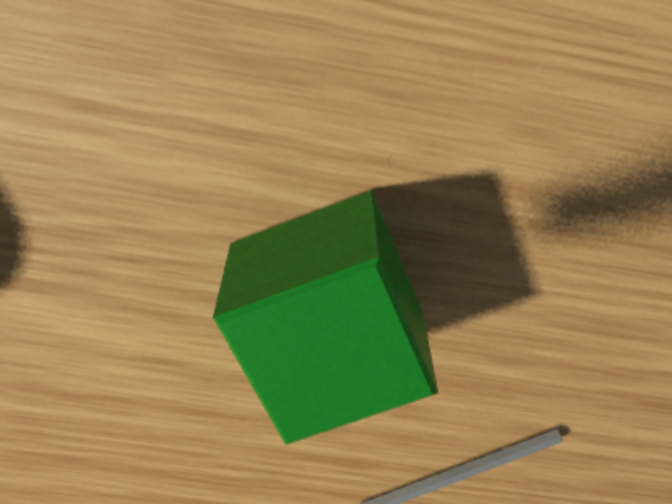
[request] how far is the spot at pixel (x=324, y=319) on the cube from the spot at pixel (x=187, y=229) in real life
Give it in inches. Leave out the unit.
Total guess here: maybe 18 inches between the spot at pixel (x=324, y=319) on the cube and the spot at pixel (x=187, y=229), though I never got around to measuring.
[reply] 2.3
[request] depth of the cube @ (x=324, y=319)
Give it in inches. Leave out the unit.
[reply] 7.7
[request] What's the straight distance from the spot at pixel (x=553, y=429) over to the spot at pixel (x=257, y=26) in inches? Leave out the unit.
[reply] 6.2
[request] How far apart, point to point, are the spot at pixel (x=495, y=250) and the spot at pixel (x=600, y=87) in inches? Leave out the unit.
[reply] 2.1
